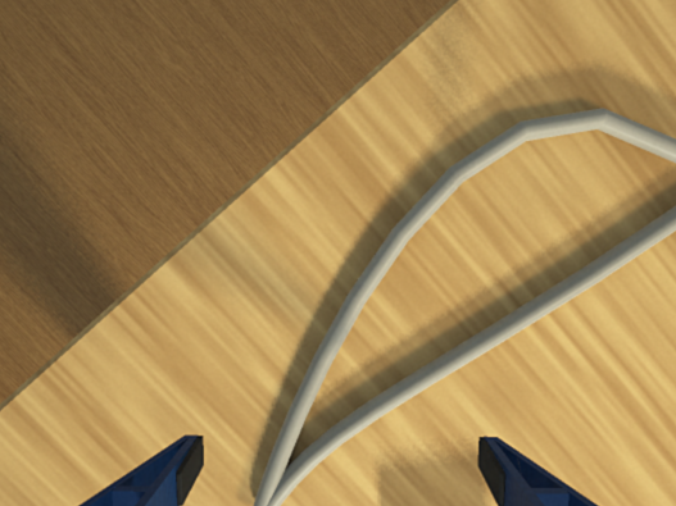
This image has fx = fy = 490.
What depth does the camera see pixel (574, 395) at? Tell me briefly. About 16.5 cm.
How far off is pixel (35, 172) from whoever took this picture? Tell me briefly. That's 91.2 cm.
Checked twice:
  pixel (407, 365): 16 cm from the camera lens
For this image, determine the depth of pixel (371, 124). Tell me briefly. The depth is 15.2 cm.
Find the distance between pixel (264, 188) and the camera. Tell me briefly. The depth is 15.4 cm.
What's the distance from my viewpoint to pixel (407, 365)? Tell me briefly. According to the information above, 16 cm.
